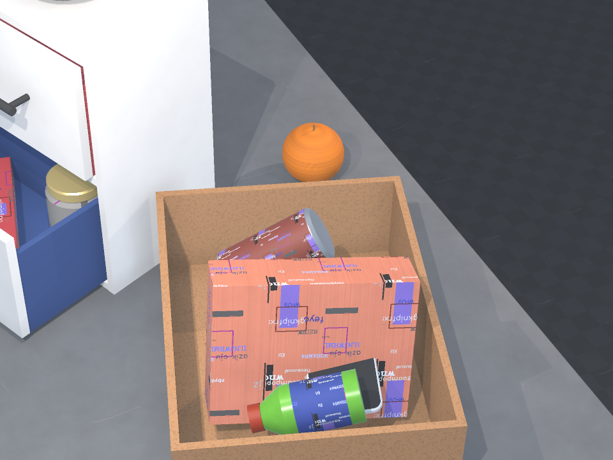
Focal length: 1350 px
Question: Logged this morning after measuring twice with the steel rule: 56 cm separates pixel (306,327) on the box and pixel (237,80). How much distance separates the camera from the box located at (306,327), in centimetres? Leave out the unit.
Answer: 120

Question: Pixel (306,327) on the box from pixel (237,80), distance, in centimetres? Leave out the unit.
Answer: 56

